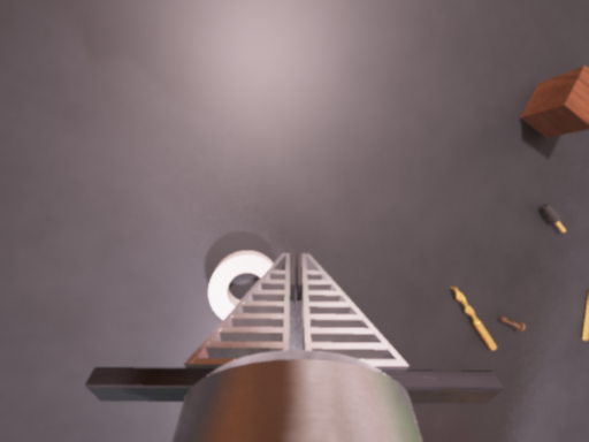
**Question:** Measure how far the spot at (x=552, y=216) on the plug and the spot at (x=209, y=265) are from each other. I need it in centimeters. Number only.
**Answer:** 35.2

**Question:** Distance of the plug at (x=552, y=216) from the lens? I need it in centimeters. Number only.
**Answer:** 28.6

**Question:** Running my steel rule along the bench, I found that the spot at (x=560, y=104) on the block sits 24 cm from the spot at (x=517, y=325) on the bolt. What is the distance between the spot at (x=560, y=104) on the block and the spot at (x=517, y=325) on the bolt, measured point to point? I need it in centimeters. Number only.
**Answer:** 24

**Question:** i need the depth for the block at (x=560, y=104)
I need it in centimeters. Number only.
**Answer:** 26.2

